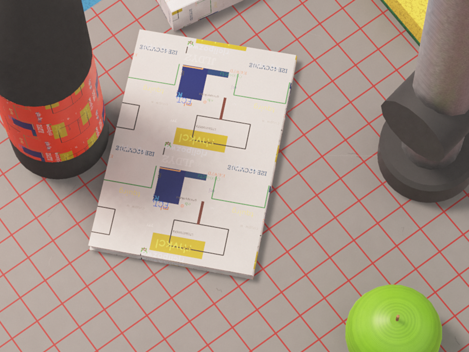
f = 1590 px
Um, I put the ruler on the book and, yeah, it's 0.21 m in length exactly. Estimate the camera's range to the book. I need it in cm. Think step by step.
Actual span = 21.0 cm (from the question)
Opposite edges: (170, 264), (214, 42)
Span in pixels = sqrt((214 - 170)^2 + (264 - 42)^2) = 226 px
Depth = focal length * actual span / span in pixels = 1590 * 21.0 / 226 = 147.7 cm
